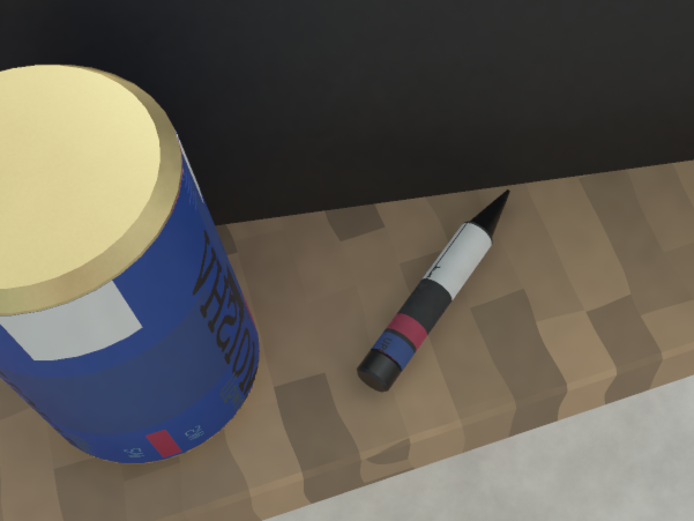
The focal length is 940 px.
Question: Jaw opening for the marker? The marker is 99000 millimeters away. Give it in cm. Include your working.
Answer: 99000 millimeters can't be right, so I'll go by the picture.
Distance from the camera ≈ 32.5 cm
Edge pixels: (424, 277), (453, 298)
Span in pixels = sqrt((453 - 424)^2 + (298 - 277)^2) = 36 px
Real span = distance from the camera * span in pixels / focal length = 32.5 * 36 / 940 = 1.2 cm
